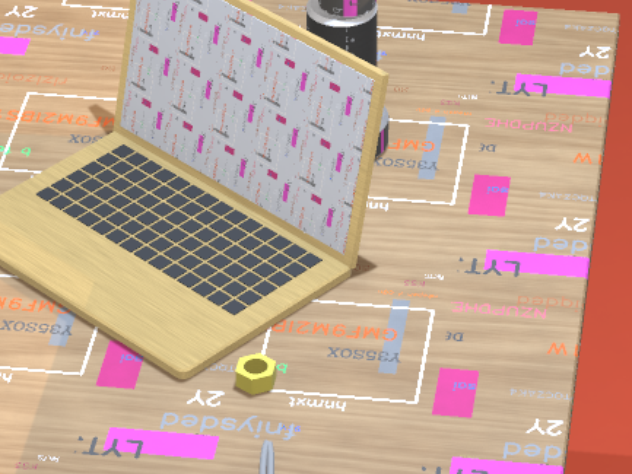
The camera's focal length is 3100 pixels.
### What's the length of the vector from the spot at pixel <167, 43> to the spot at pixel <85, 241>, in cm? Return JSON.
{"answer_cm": 21}

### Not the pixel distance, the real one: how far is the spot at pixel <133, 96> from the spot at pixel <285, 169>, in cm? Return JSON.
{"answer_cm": 20}

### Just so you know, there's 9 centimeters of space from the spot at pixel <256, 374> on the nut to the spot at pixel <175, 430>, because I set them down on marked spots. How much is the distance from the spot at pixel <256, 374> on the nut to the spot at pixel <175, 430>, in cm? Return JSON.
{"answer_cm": 9}

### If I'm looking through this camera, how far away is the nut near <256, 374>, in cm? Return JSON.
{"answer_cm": 270}

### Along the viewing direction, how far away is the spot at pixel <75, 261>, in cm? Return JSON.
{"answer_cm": 284}

